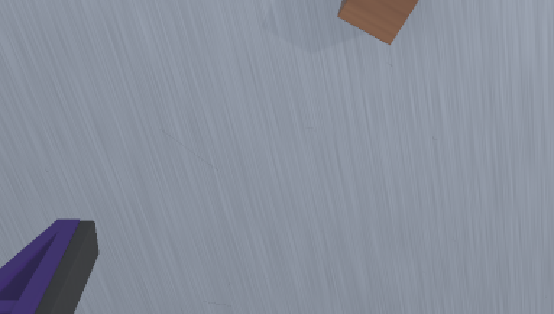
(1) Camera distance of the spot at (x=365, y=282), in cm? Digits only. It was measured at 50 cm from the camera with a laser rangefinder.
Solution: 50
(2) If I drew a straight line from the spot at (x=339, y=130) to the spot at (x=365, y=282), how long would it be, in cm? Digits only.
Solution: 12.2
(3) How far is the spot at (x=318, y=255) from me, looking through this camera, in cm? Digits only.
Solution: 49.4
